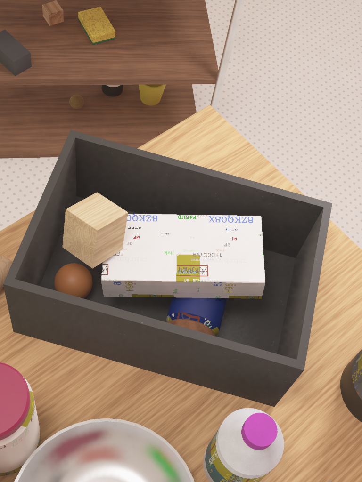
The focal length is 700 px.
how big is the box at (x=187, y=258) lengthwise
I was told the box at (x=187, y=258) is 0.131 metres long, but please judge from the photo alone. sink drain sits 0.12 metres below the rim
Roughly 0.159 metres
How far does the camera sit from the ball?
Roughly 0.769 metres
